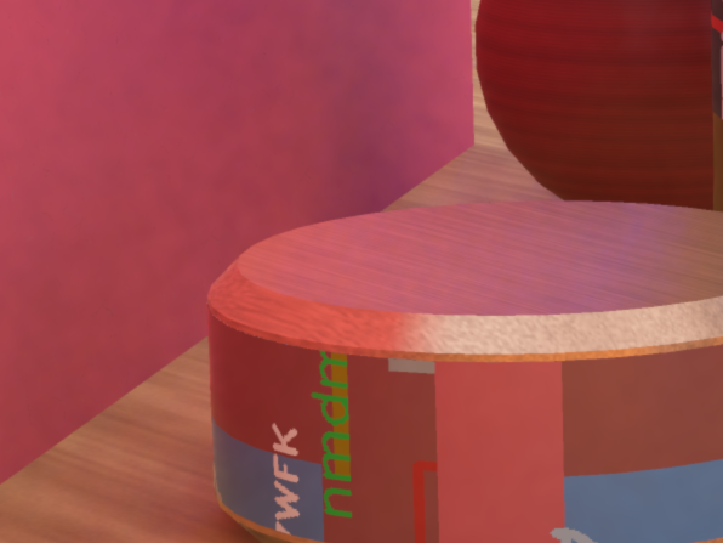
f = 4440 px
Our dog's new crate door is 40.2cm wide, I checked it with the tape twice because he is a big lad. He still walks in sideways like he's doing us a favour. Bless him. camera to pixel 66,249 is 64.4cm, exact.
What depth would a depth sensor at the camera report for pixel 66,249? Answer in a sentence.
The camera is separated from pixel 66,249 by 64.4cm.
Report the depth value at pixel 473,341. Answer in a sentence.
Seen from the camera, pixel 473,341 lies at a depth of 55.1cm.
